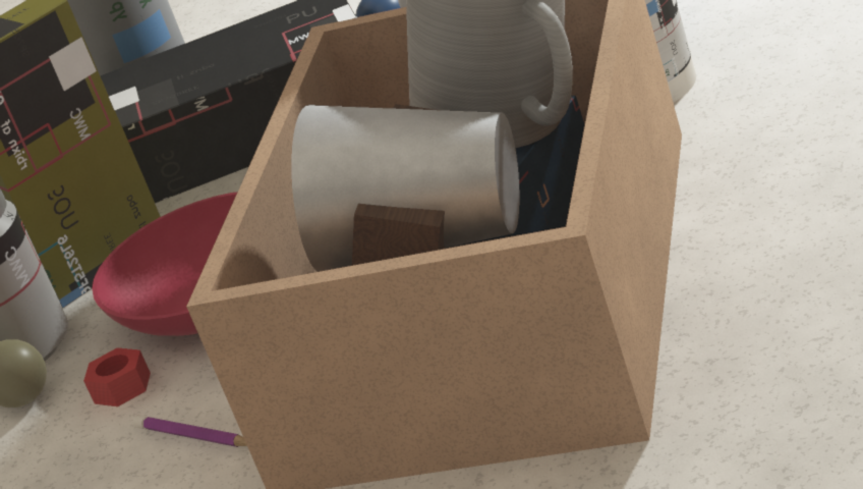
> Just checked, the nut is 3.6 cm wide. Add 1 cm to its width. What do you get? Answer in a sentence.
It works out to 4.6 cm.
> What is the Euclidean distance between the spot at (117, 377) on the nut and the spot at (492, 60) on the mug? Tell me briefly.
Straight line: 28.1 cm.
